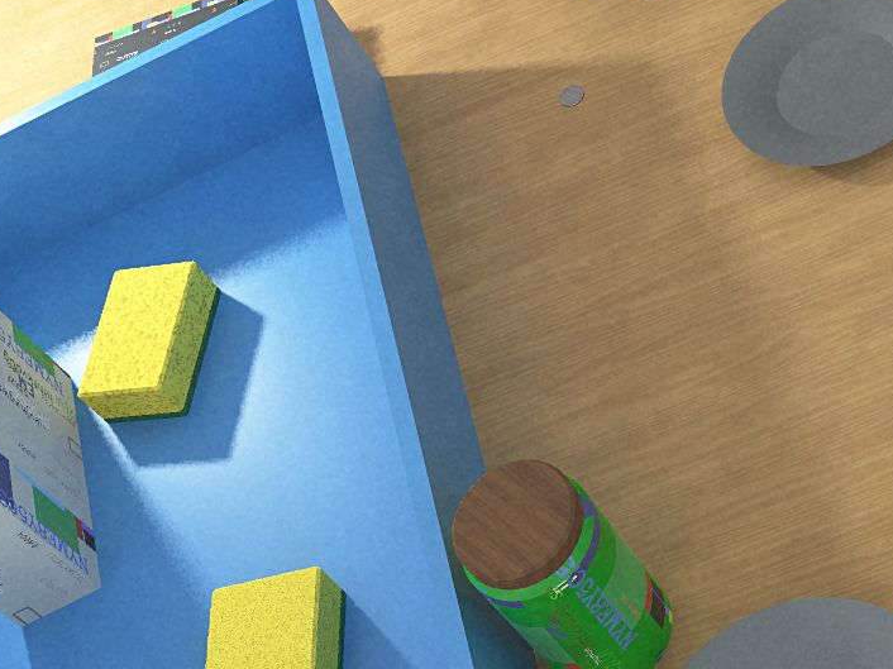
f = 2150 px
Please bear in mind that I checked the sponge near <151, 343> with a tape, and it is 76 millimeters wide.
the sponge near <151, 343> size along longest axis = 112 millimeters
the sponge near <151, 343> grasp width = 76 millimeters
